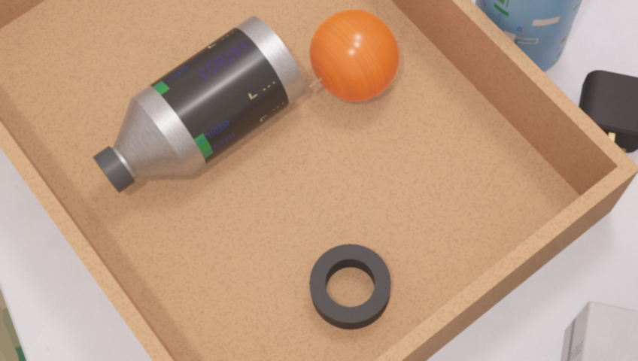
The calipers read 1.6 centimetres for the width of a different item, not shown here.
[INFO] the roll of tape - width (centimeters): 5
